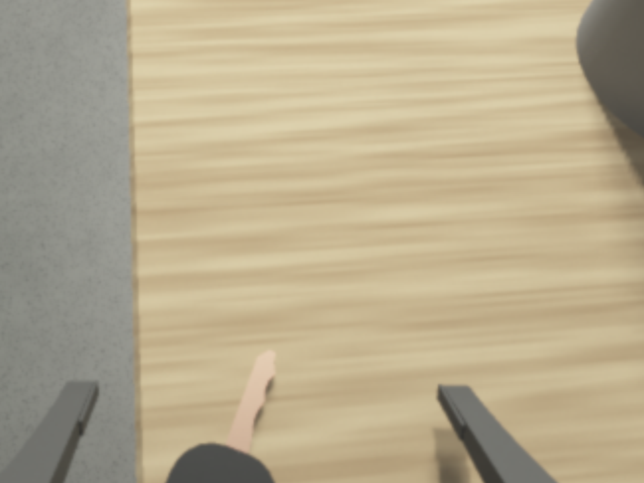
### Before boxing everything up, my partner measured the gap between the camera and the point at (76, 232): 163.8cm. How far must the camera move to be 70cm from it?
That comes to 93.8cm.

